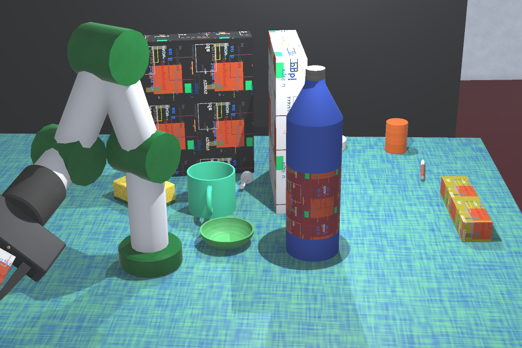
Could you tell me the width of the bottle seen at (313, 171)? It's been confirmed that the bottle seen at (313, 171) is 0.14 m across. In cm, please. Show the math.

Physical size ≈ 14.0 cm (given)
No estimate is needed, so the answer is 14.0 cm.
